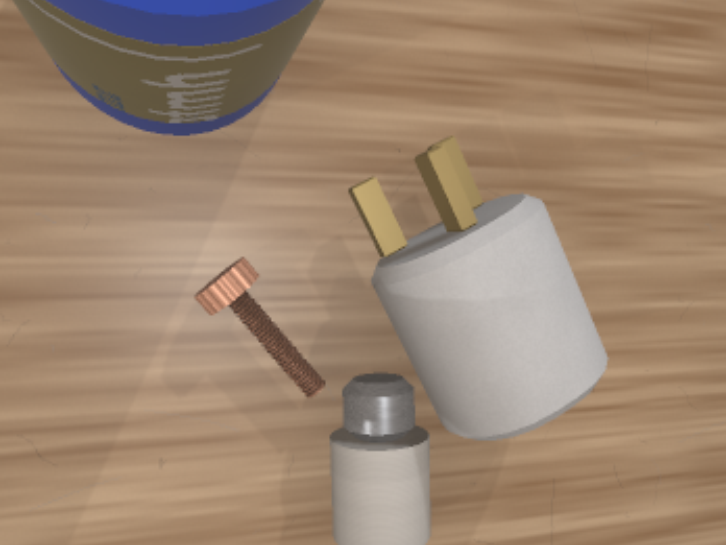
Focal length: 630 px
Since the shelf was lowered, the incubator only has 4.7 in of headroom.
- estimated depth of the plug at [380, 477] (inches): 5.5
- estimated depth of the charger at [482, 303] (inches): 5
